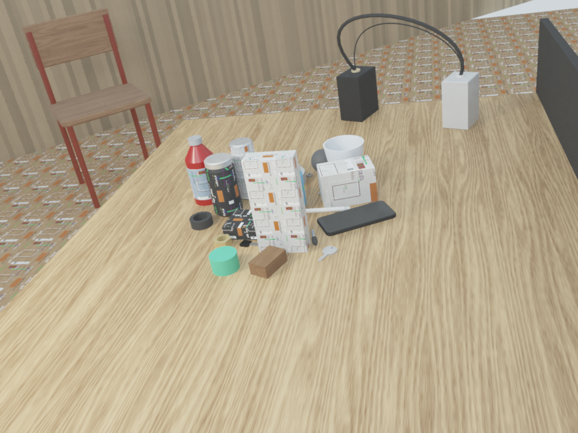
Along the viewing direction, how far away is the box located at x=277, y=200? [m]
The box located at x=277, y=200 sits about 1.064 metres away.
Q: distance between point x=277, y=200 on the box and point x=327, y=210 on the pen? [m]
I get 0.192 metres.
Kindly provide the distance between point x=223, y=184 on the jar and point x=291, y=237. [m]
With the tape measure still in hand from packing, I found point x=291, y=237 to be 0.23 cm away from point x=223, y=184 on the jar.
I think there's been a mix-up: it looks like 0.226 metres, not 0.23 cm.
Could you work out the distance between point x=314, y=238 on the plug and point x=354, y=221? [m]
Straight line: 0.094 metres.
